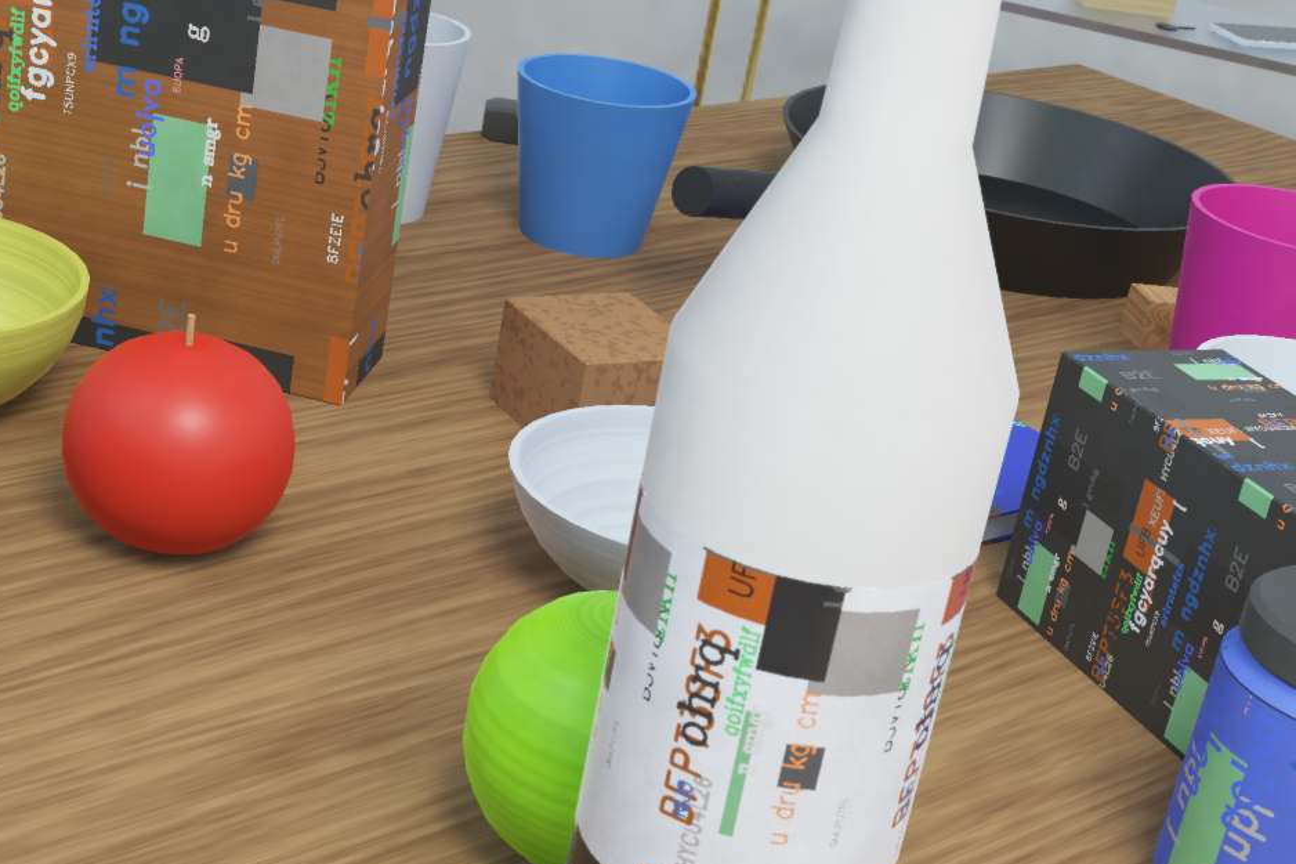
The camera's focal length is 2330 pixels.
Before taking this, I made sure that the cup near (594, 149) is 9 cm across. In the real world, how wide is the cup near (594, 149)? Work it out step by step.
True size: about 9.0 cm (your figure)
So the width is 9.0 cm.
